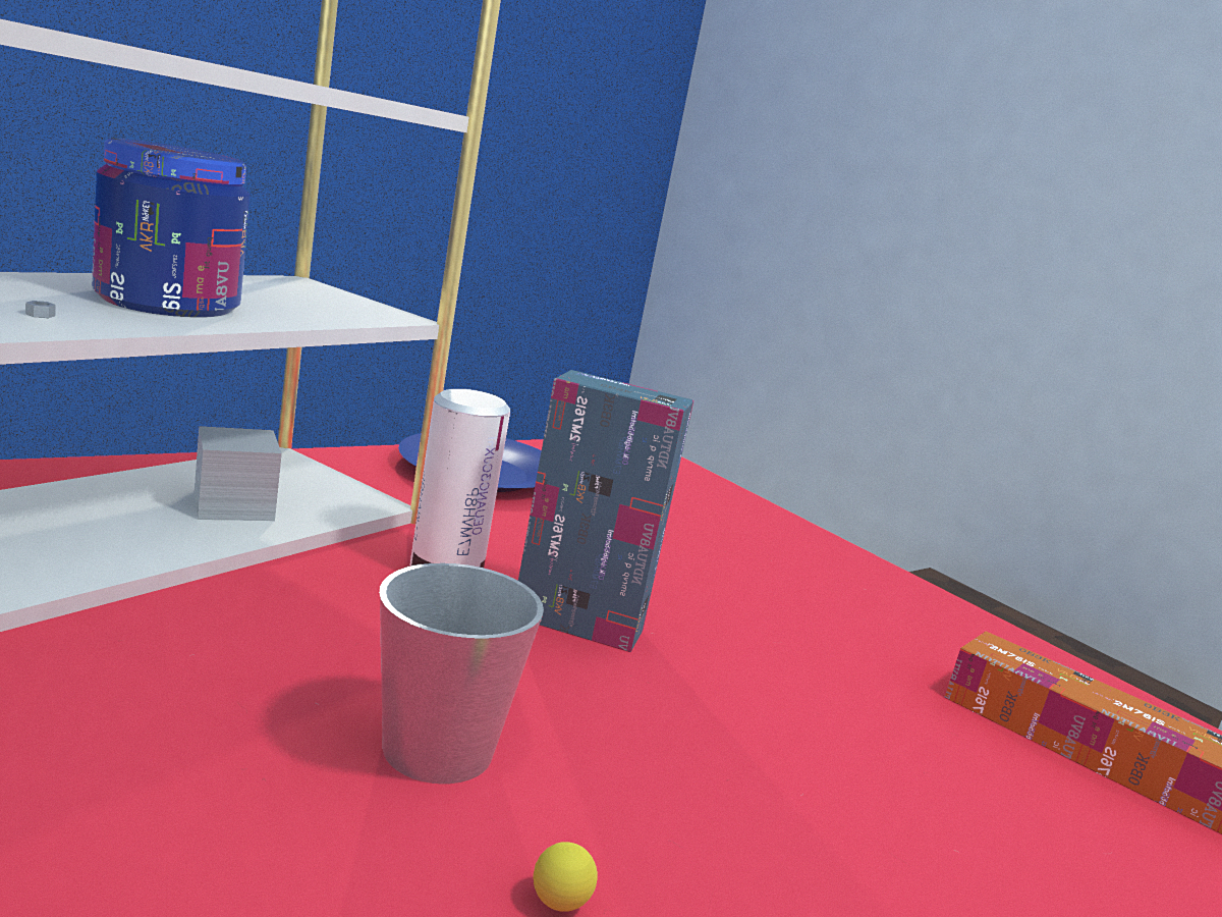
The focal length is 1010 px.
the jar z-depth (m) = 0.608
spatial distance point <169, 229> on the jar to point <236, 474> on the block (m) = 0.185
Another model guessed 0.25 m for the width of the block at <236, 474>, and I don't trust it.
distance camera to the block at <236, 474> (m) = 0.717
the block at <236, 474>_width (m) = 0.055
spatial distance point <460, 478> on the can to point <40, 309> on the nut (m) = 0.268
